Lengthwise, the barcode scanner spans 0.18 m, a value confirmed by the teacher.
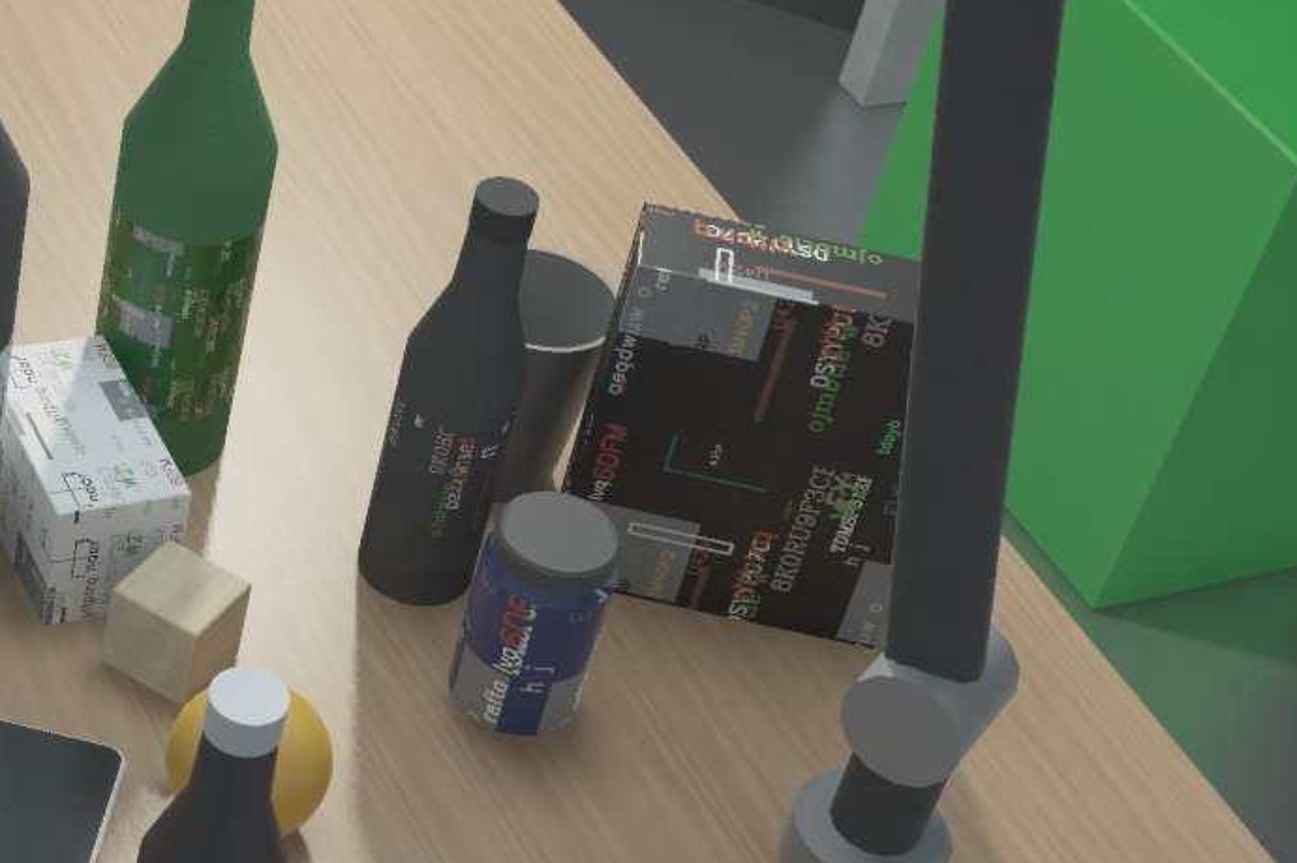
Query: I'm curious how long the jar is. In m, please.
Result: 0.12
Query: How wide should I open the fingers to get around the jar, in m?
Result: 0.06
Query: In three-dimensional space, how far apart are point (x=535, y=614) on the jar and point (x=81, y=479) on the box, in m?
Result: 0.22
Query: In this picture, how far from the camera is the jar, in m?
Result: 1.34
